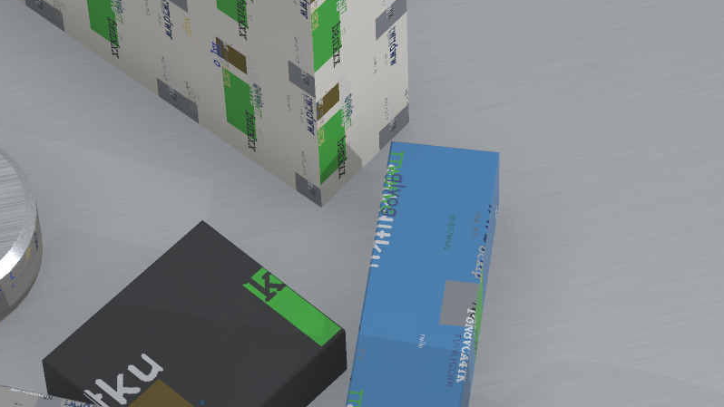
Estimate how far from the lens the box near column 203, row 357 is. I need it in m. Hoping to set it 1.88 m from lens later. ~1.46 m
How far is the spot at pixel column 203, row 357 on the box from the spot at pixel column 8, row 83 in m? ~0.18 m
